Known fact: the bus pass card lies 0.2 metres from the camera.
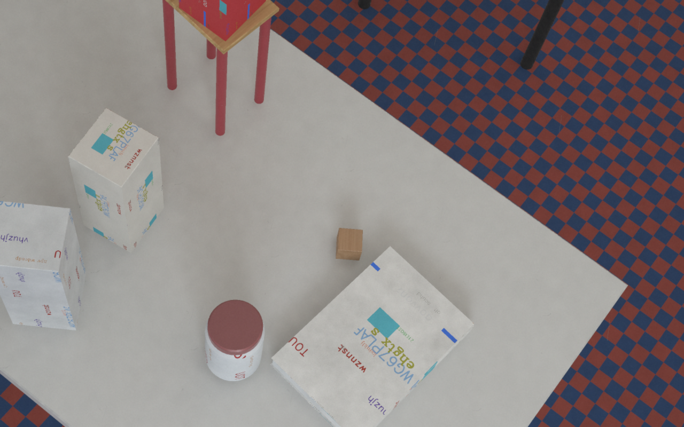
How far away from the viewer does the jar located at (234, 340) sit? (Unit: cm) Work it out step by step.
Real size: about 6.5 cm
Opposite edges: (205, 340), (263, 340)
Size in the image = 263 - 205 = 58 px
Focal length: about 1210 px
Depth = focal length * real size / size in the image = 1210 * 6.5 / 58 = 135.6 cm
